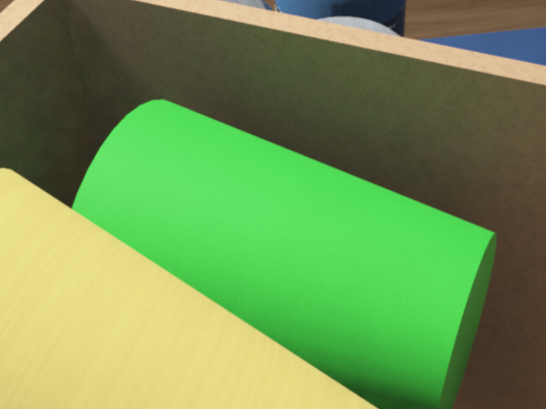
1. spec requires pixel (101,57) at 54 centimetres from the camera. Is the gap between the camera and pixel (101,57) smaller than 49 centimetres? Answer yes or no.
Yes.
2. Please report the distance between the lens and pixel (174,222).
25 centimetres.
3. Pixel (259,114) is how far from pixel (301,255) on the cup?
9 centimetres.
